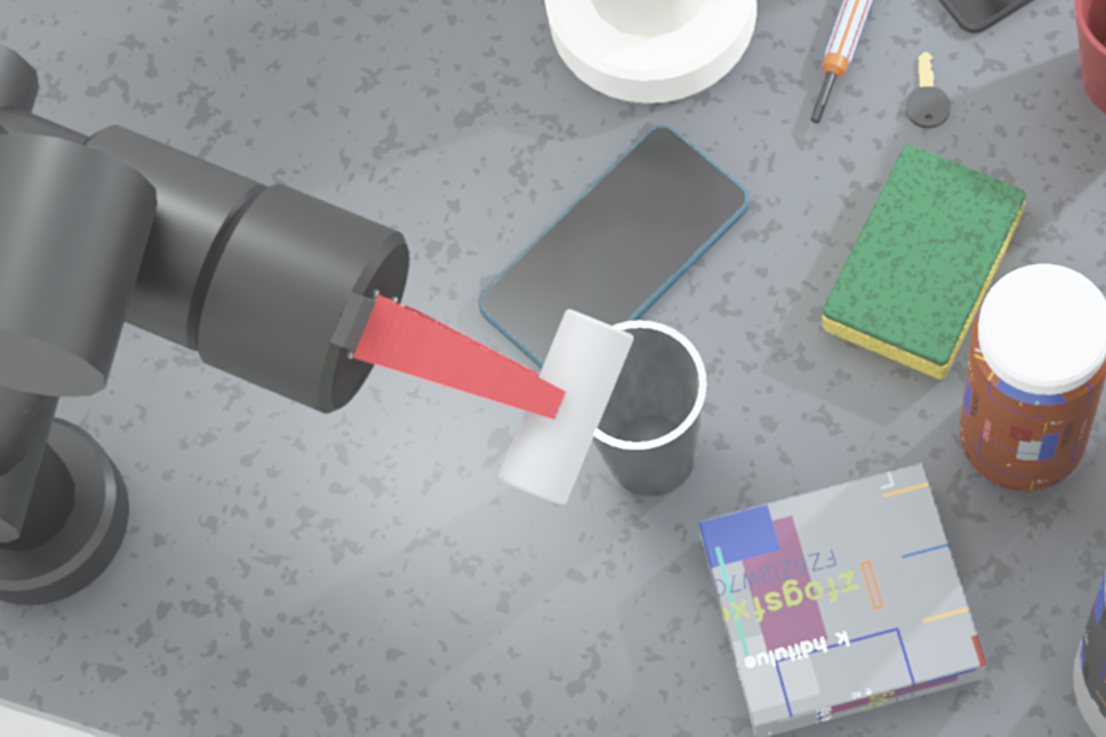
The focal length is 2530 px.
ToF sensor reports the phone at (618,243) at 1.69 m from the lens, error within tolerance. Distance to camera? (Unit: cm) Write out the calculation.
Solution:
Distance from the camera ≈ 169.0 cm, as given
There's nothing to calculate: the depth is 169.0 cm.
